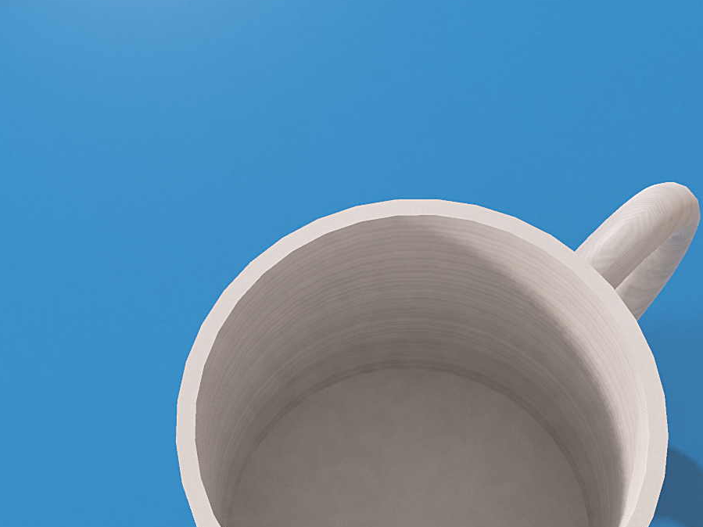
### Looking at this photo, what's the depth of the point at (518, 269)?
11.3 in.

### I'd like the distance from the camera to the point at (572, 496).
13.1 in.

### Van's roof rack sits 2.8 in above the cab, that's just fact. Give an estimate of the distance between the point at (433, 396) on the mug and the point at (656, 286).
2.1 in.

